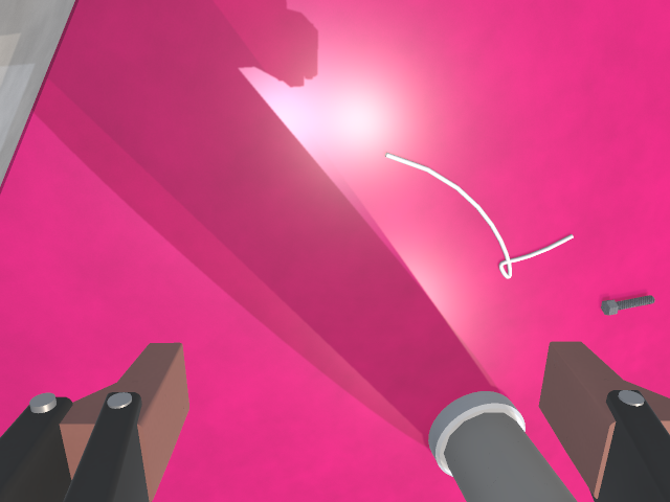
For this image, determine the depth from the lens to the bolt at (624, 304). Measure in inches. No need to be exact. 18
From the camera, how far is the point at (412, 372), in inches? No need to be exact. 18
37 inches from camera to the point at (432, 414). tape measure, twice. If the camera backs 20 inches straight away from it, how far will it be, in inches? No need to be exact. 57
